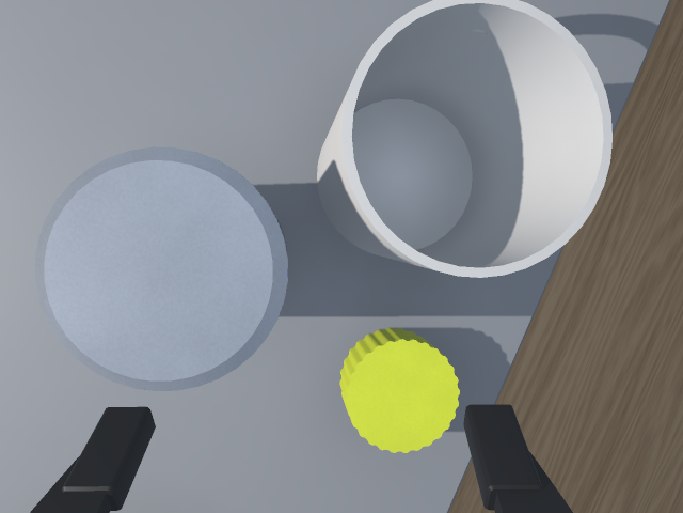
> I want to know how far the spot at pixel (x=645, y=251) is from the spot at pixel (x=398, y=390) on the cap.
1.1 metres
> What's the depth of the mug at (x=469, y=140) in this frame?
0.25 metres
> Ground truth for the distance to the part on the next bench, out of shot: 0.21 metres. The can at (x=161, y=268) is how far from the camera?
0.13 metres
